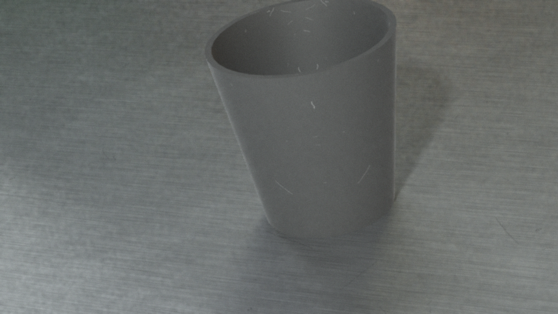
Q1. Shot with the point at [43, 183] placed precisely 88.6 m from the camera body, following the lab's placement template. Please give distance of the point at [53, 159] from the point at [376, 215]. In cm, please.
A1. Approximately 19.6 centimeters

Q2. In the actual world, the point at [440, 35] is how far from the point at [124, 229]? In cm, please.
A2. Approximately 23.1 centimeters

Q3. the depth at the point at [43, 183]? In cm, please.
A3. It looks closer to 88.6 centimeters, so I'd double-check that 88.6 m.

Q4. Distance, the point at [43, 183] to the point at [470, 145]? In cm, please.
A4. Approximately 21.2 centimeters

